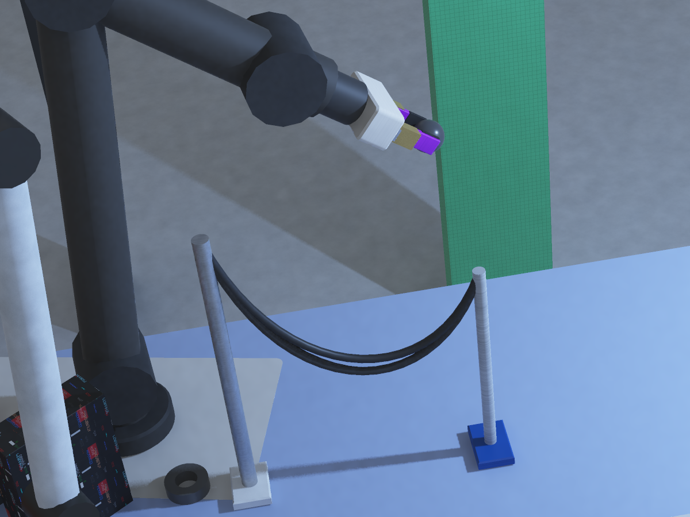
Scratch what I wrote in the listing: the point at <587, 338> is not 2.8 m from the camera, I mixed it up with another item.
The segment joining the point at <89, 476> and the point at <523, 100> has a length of 1.54 m.
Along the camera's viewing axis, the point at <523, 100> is 3.27 m out.
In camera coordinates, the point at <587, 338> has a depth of 2.31 m.
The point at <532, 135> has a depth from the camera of 3.33 m.
